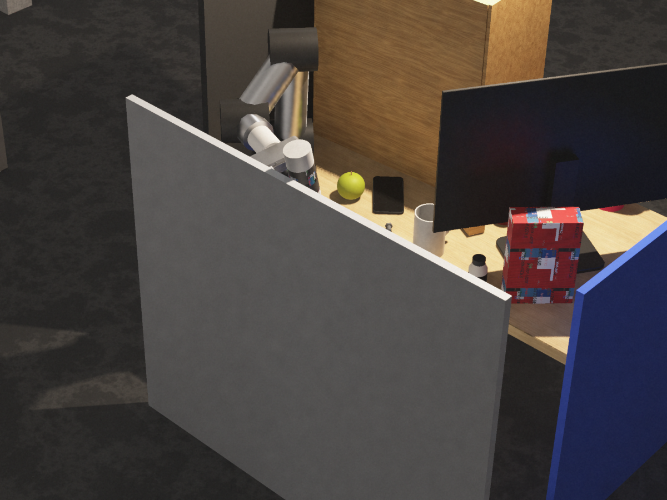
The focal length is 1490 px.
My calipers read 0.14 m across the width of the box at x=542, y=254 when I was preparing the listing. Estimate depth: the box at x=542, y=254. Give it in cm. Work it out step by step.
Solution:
Real size ~ 14.0 cm, as given
Opposite edges: (504, 250), (578, 258)
Size in the image = sqrt((578 - 504)**2 + (258 - 250)**2) = 74 px
Depth = focal length * real size / size in the image = 1490 * 14.0 / 74 = 281.9 cm
